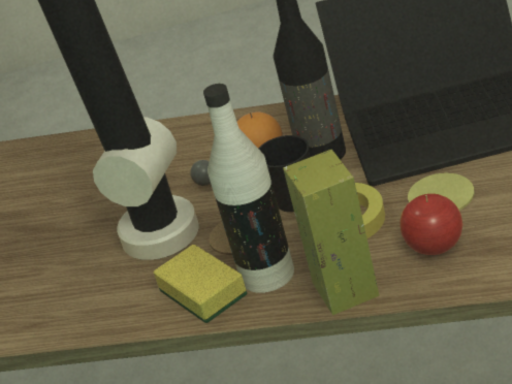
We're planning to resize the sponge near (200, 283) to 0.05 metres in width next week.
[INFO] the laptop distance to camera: 1.89 metres.
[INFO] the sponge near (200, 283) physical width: 0.08 metres.
